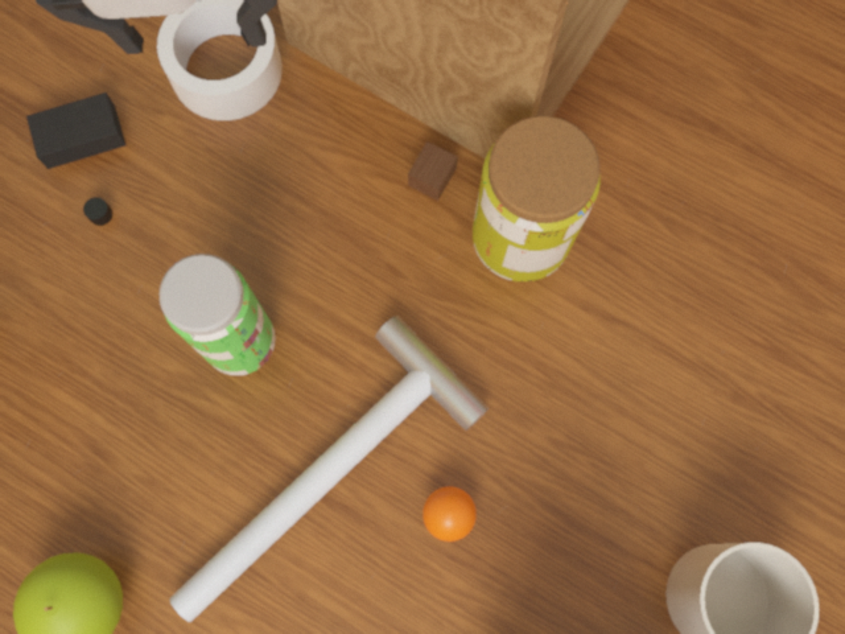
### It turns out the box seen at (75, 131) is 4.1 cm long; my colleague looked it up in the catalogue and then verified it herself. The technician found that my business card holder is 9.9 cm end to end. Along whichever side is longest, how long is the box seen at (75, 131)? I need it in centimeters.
4.1 centimetres.

